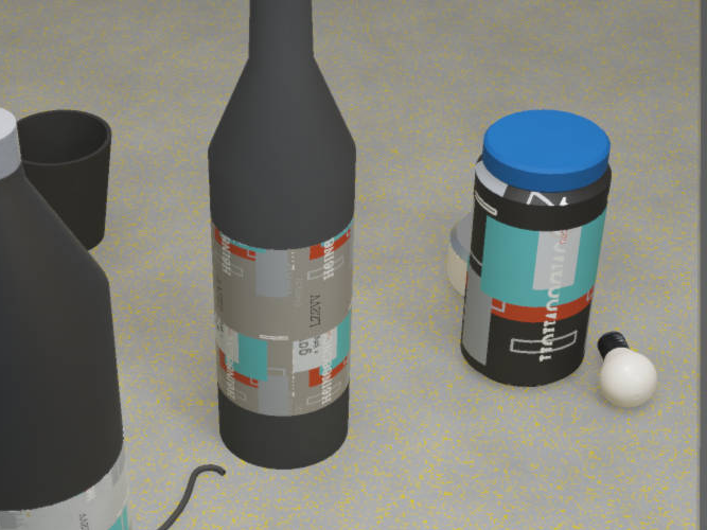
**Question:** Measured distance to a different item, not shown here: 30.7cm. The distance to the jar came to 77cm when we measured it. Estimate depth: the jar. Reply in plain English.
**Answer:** The camera is 77cm from the jar.

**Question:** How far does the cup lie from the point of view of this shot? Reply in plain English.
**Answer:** That's 90.8cm.

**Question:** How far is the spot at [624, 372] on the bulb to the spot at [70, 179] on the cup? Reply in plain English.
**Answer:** Straight line: 33.2cm.

